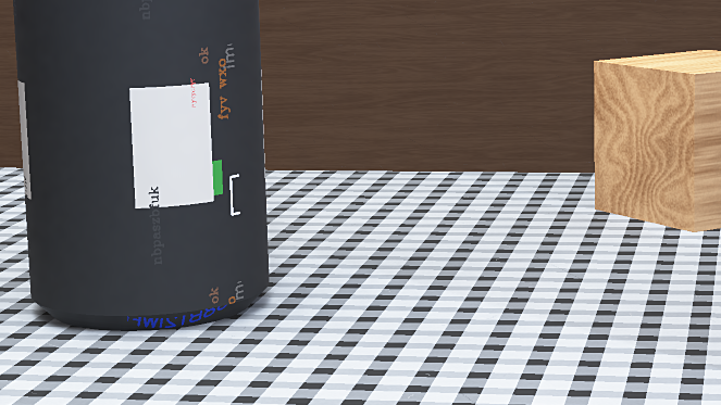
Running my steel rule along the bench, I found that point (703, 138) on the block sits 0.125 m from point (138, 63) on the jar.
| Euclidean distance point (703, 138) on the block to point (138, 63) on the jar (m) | 0.125 |
